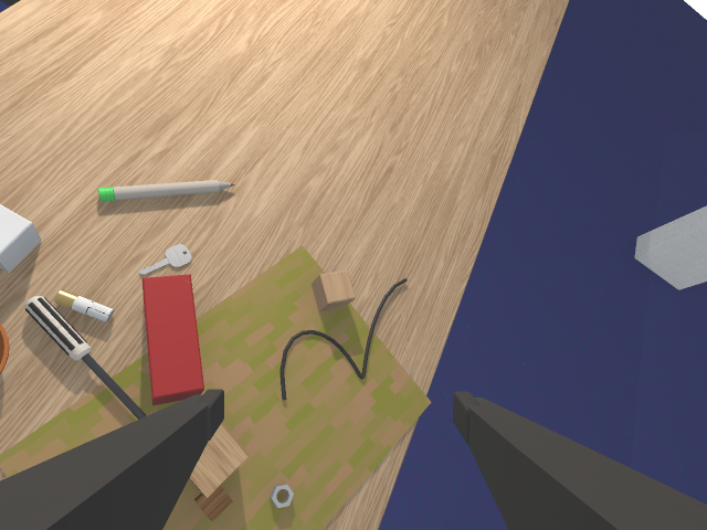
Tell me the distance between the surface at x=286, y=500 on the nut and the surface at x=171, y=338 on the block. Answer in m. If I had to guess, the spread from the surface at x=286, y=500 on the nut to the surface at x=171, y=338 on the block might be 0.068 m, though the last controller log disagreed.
0.197 m
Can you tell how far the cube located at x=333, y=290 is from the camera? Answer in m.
0.517 m
